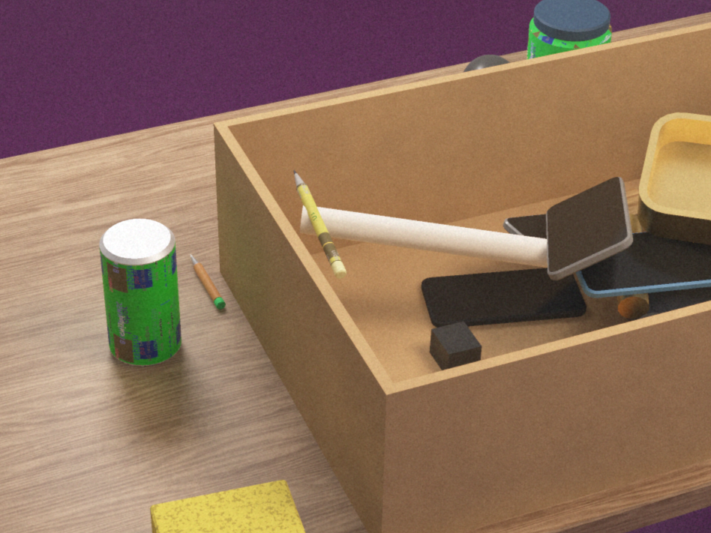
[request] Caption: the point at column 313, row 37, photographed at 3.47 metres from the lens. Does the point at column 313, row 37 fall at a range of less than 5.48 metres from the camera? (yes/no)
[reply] Yes.
